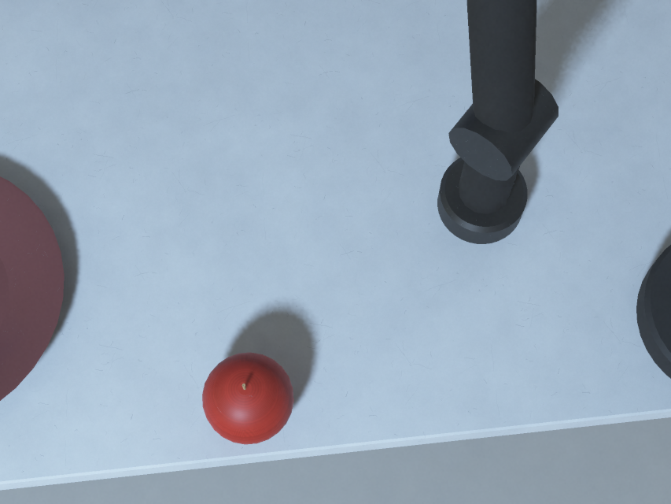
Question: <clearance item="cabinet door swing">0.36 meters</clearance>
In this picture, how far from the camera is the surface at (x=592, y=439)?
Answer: around 1.76 meters

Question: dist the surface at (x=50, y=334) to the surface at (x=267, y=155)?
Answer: around 0.25 meters

